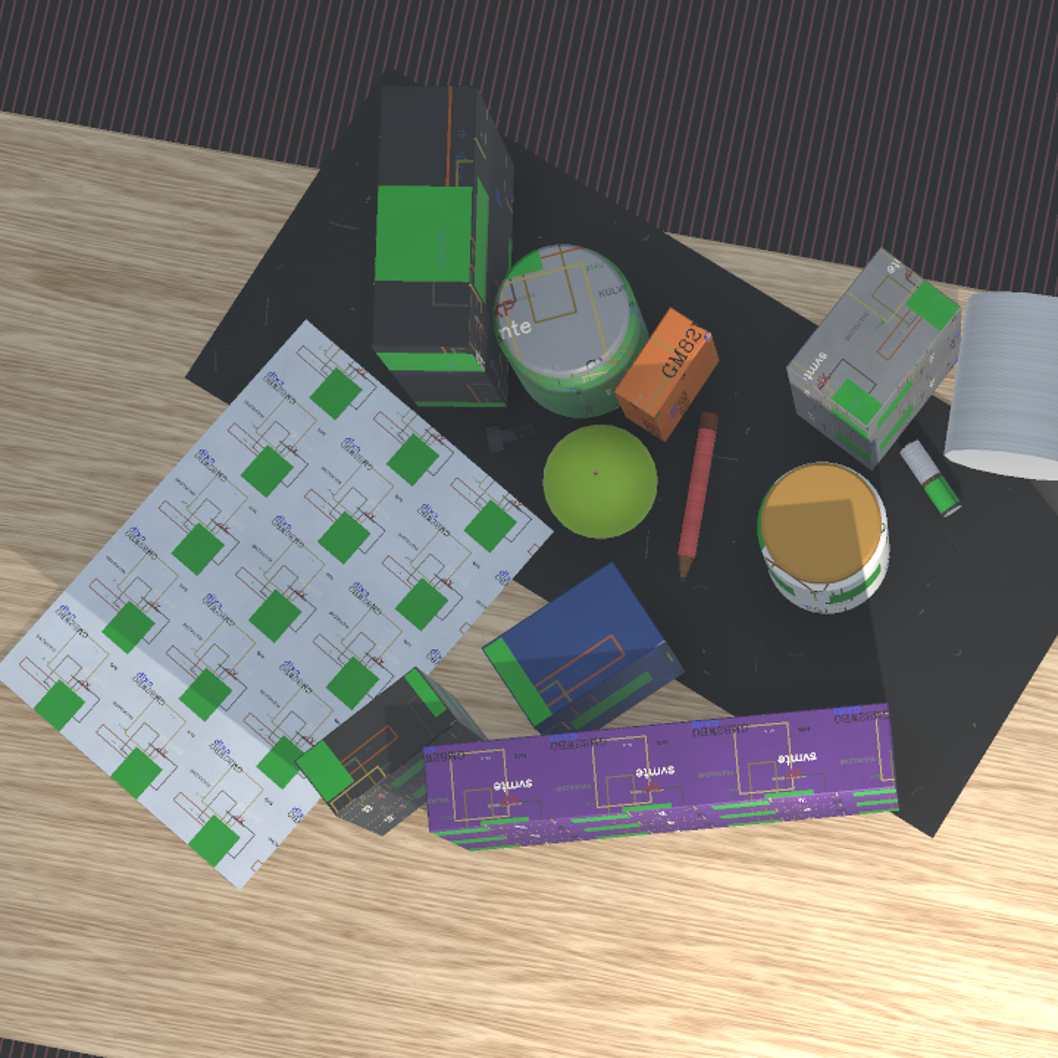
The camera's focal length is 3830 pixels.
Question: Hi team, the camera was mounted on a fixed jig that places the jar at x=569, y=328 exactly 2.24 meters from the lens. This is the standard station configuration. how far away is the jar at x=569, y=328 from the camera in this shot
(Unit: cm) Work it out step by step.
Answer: Distance = 224.0 cm (given)
So the depth is 224.0 cm.
